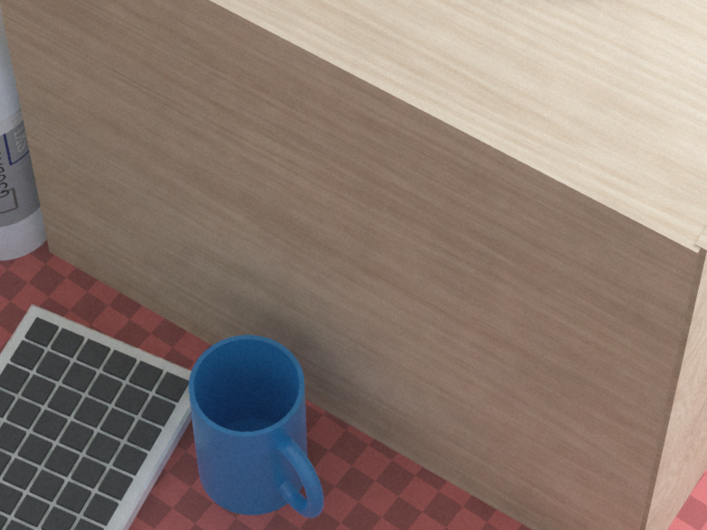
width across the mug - 0.07 meters
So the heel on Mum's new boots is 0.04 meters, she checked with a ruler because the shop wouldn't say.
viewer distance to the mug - 1.51 meters
